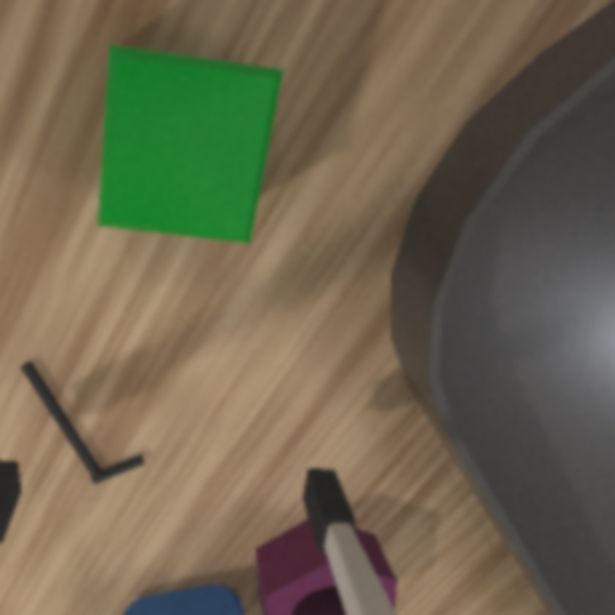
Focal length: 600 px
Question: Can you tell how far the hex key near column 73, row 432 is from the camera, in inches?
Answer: approx. 6 inches

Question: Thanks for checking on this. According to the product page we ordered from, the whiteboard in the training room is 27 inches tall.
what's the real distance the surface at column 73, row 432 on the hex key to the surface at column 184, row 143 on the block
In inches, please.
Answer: approx. 3.4 inches

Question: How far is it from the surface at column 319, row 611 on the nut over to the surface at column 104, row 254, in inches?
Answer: approx. 5.3 inches

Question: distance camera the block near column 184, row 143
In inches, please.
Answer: approx. 4.4 inches

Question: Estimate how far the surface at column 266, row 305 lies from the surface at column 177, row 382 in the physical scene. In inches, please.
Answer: approx. 1.2 inches

